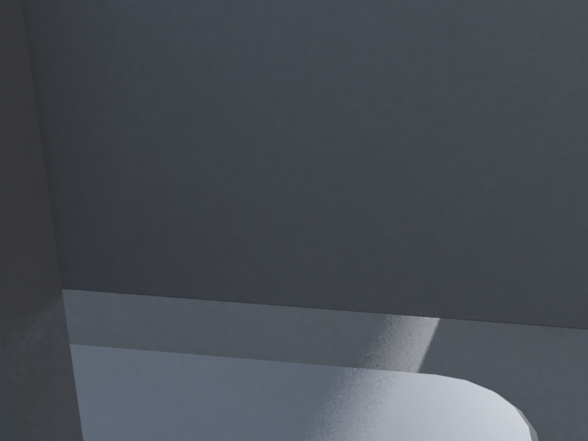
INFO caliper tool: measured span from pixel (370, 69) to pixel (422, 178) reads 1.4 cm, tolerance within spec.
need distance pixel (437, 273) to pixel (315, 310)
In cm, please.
I get 12 cm.

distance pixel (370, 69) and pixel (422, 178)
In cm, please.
It comes to 1.4 cm.

